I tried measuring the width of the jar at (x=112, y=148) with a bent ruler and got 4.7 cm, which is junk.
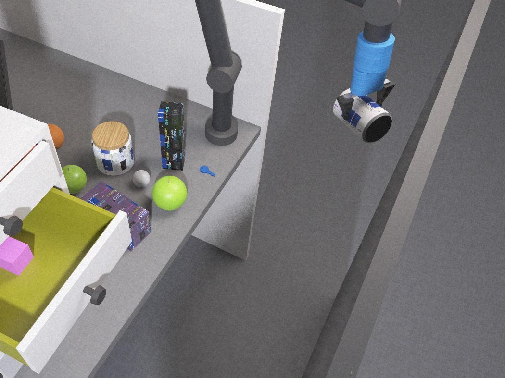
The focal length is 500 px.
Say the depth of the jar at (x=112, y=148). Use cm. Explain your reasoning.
Actual size ≈ 8.5 cm
Endpoints: (94, 152), (131, 144)
Apparent size = √((131 - 94)² + (152 - 144)²) = 38 px
Depth = focal length × actual size / apparent size = 500 × 8.5 / 38 = 111.8 cm
